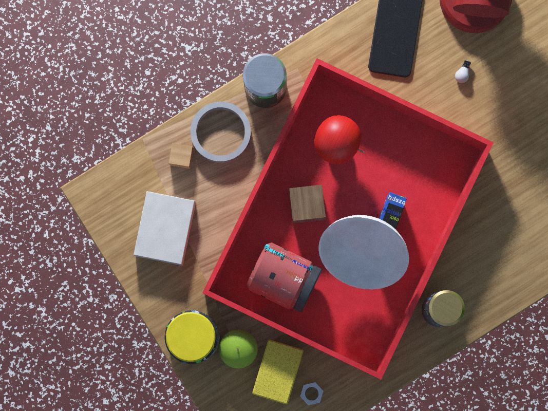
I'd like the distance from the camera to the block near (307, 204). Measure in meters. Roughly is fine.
2.4 m.
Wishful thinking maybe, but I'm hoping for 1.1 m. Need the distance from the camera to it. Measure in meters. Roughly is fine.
2.4 m.
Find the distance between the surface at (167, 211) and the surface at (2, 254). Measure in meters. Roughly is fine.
1 m.
